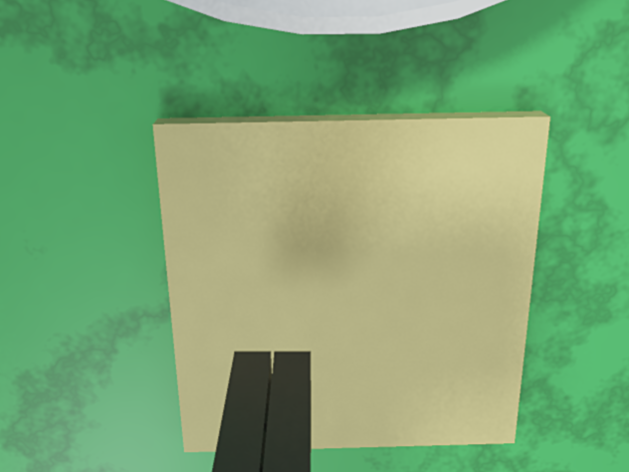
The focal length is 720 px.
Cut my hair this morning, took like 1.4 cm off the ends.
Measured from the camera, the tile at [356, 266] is 19.1 cm away.
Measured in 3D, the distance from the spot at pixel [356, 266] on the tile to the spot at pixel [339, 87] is 4.7 cm.
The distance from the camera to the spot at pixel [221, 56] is 17.6 cm.
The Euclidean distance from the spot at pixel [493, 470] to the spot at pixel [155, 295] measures 11.8 cm.
